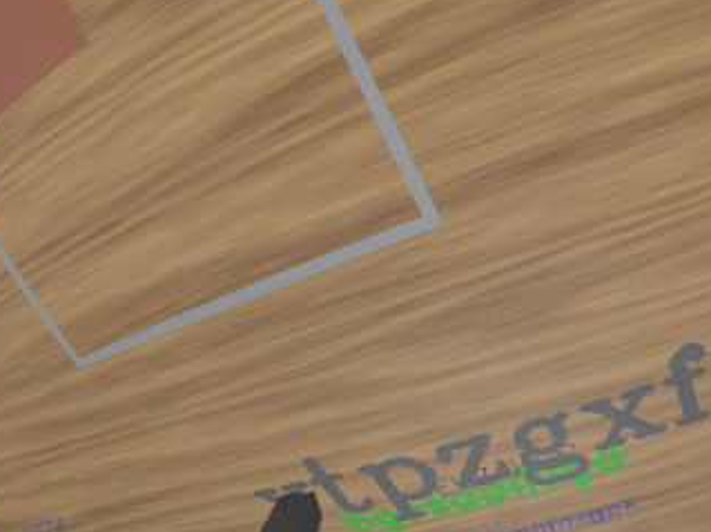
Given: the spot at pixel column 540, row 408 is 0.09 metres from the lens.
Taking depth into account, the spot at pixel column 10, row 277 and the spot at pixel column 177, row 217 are 0.036 metres apart.
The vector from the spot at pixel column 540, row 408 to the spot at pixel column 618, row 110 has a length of 0.045 metres.
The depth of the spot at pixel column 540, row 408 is 0.09 metres.
